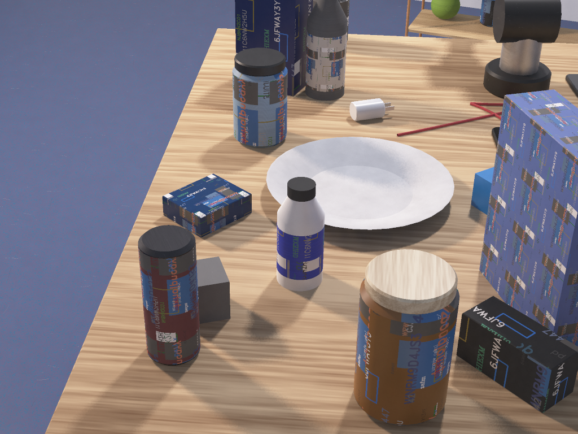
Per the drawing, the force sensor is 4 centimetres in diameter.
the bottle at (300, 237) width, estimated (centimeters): 4.9
